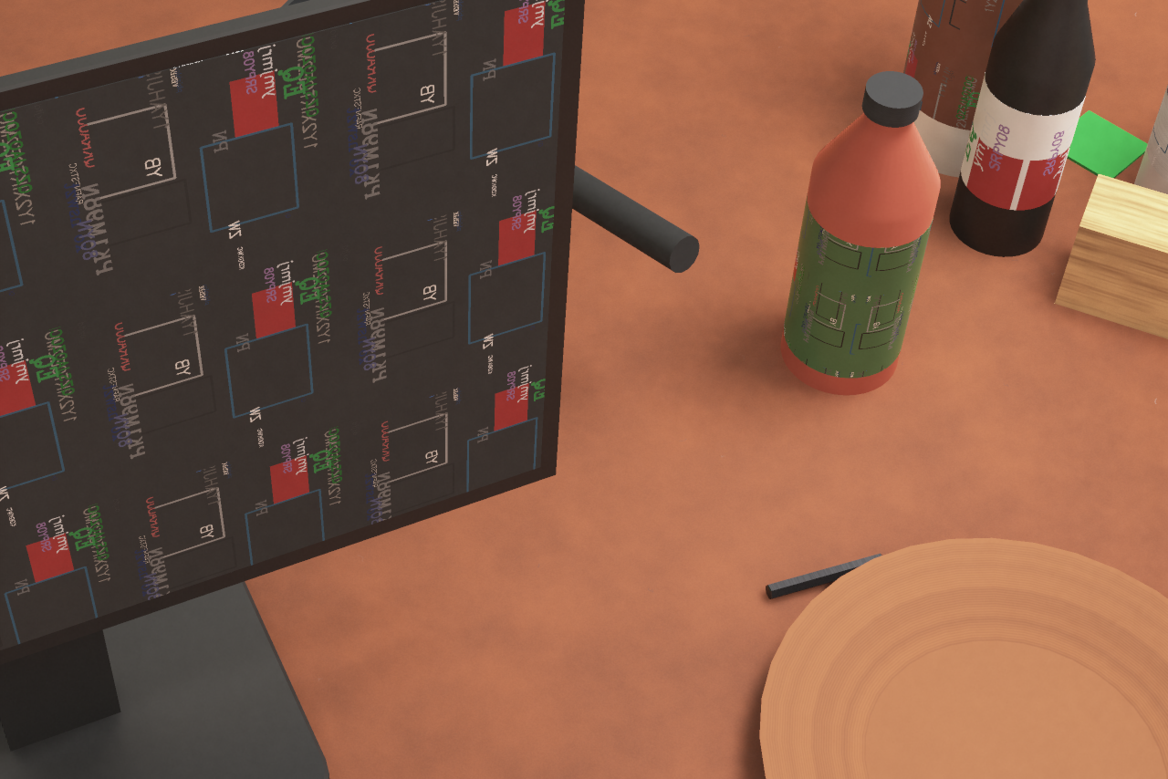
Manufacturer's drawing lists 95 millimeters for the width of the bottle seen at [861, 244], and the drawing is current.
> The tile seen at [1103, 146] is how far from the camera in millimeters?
1858 millimeters.
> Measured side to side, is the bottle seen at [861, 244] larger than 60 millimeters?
Yes.
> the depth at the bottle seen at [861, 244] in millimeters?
1514 millimeters.
